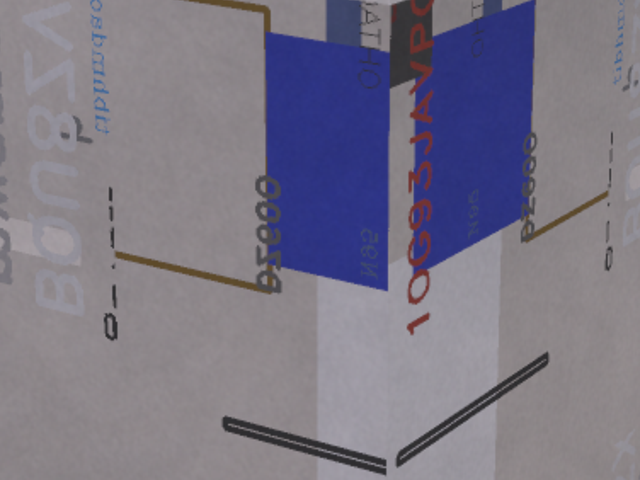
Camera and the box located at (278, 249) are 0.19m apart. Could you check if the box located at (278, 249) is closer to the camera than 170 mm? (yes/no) no
